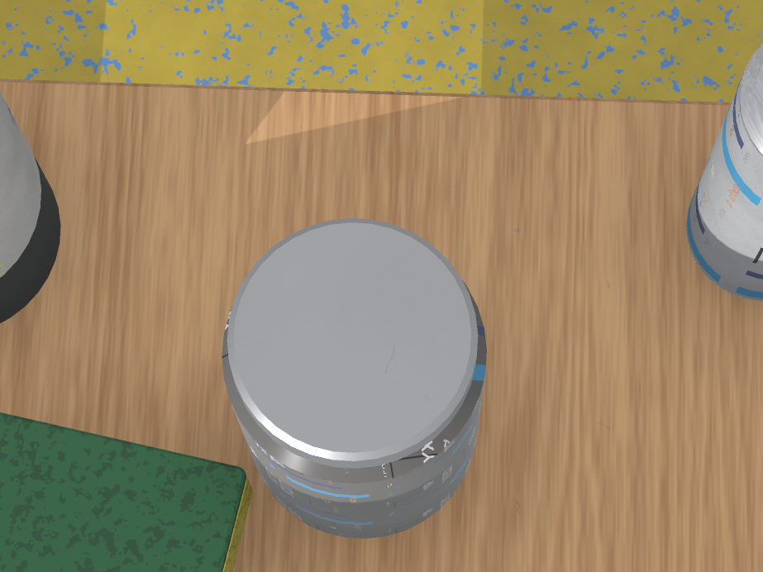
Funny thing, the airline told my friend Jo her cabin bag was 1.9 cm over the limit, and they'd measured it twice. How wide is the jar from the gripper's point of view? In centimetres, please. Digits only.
7.7
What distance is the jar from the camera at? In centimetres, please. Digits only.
59
